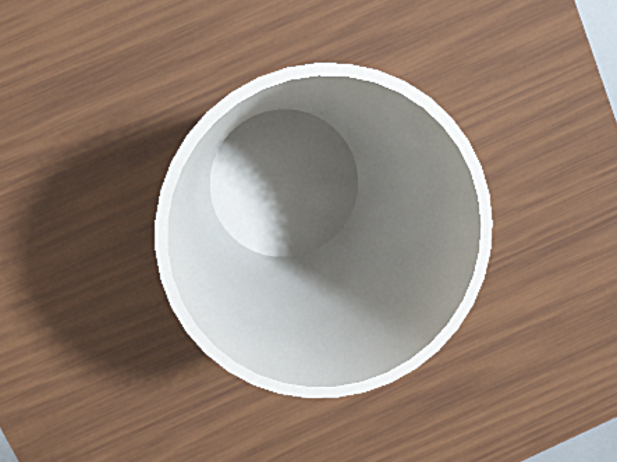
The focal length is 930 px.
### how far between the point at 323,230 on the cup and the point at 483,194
114 mm

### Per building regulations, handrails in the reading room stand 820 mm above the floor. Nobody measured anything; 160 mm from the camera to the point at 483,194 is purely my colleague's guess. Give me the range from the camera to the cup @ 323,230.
347 mm

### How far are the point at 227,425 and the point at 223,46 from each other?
144 mm

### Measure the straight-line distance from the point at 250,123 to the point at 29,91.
78 mm

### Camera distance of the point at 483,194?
241 mm

